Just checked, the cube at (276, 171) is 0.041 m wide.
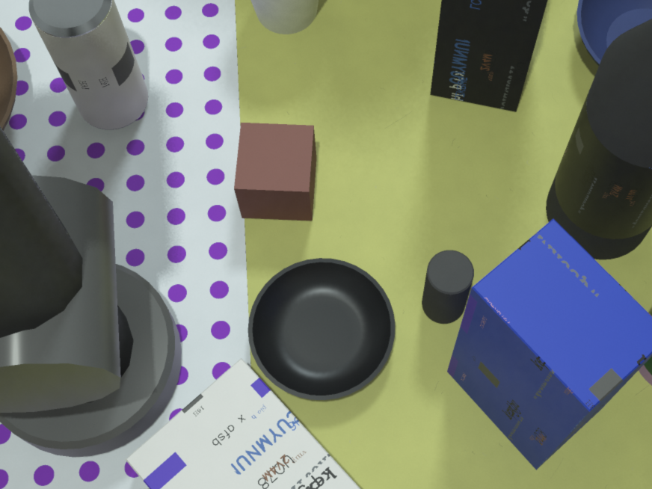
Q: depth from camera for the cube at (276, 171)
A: 0.536 m
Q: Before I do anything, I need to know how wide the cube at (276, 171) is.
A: 0.041 m
